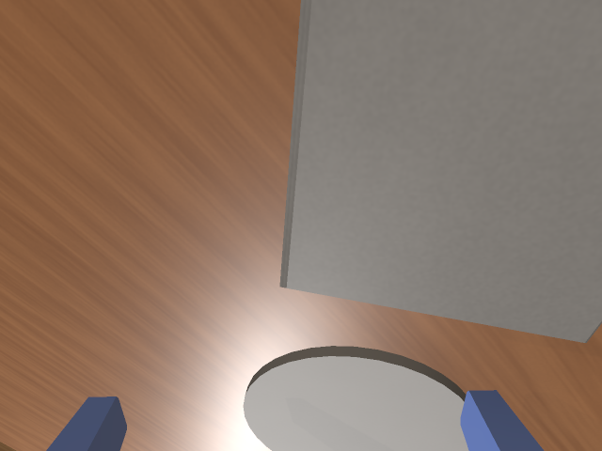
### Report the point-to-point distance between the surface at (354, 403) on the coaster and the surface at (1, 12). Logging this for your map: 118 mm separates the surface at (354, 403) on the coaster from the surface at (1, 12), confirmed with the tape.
118 mm

